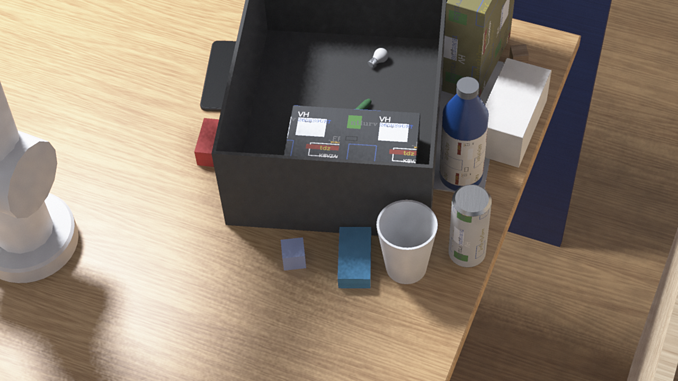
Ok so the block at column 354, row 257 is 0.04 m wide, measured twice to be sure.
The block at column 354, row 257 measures 0.04 m across.
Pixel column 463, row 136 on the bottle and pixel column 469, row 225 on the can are 0.12 m apart.
